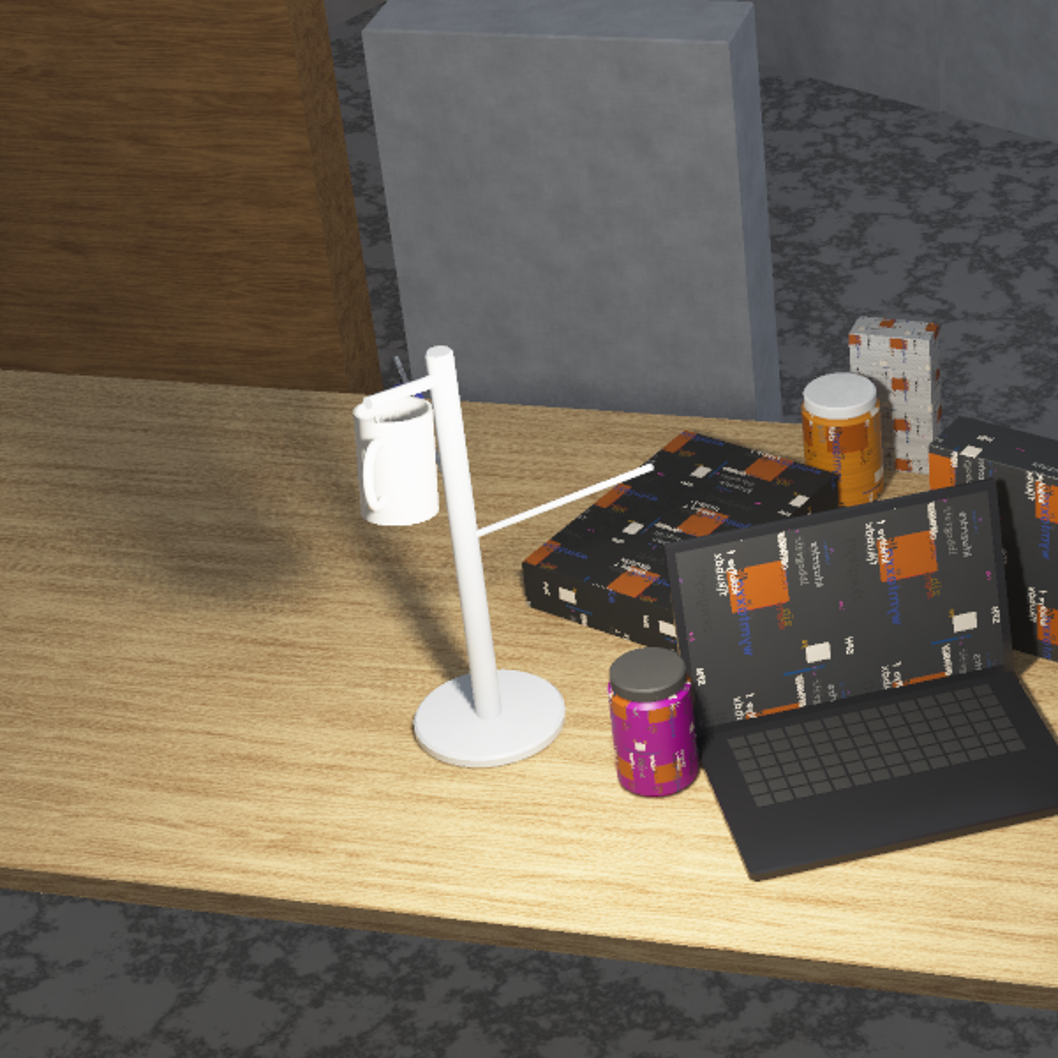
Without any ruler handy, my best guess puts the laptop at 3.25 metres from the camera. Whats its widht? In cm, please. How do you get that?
Depth ≈ 284.7 cm
Edges: (693, 716), (1010, 646)
Span in pixels = √((1010 - 693)² + (716 - 646)²) = 325 px
Focal length ≈ 2950 px
True span = depth · span in pixels / focal length = 284.7 · 325 / 2950 = 31.4 cm
